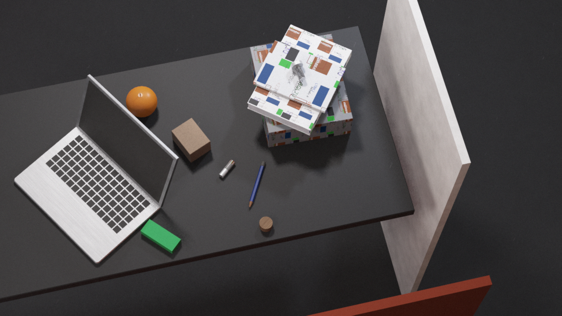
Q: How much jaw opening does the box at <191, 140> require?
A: 0.2 ft.
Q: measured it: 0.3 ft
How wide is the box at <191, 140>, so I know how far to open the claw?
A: 0.3 ft.
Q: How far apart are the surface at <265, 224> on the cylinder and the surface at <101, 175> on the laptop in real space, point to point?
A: 1.8 ft.
